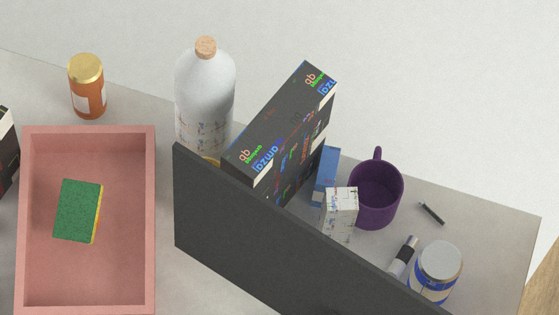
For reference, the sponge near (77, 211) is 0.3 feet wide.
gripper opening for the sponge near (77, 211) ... 0.3 feet
